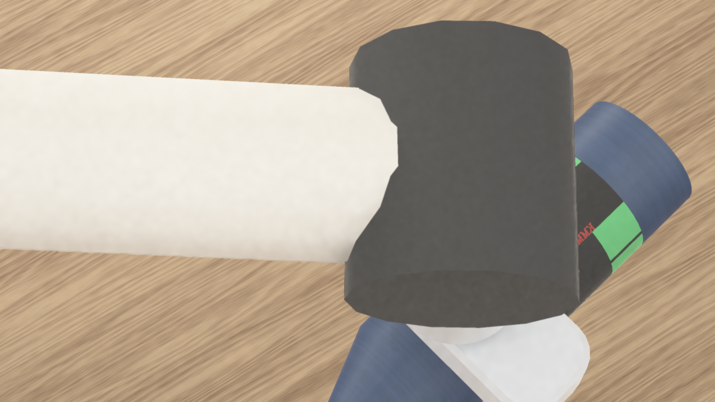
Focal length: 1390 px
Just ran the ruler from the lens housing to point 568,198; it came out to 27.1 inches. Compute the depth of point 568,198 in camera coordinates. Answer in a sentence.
Point 568,198 has a depth from the camera of 27.1 inches.
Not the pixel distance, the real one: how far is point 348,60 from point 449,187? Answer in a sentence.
The segment joining point 348,60 and point 449,187 has a length of 38.5 inches.
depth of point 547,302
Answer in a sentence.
The depth of point 547,302 is 27.6 inches.
